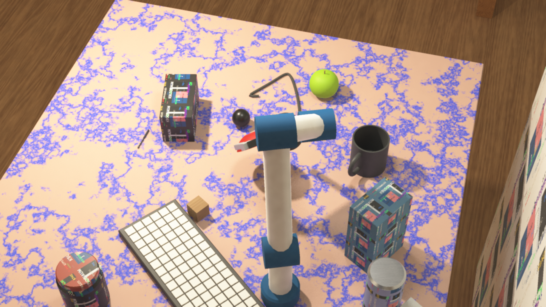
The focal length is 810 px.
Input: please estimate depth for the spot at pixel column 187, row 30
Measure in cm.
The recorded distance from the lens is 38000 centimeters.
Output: I think there's been a mix-up: it looks like 196 centimeters, not 38000 centimeters.
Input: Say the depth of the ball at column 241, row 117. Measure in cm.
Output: about 173 centimeters
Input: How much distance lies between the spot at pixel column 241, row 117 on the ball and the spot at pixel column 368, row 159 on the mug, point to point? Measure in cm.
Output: about 29 centimeters
